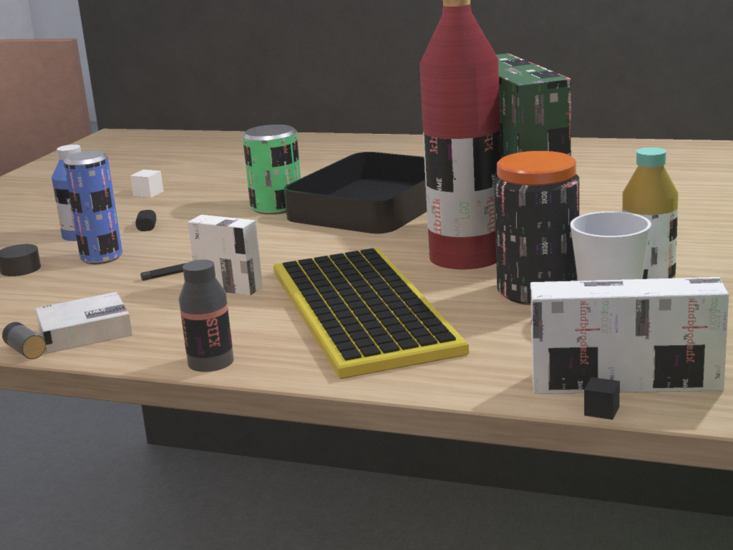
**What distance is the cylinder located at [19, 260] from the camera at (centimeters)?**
137.7

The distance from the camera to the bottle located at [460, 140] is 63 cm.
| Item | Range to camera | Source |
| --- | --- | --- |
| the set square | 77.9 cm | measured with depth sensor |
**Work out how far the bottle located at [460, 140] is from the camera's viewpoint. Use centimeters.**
63

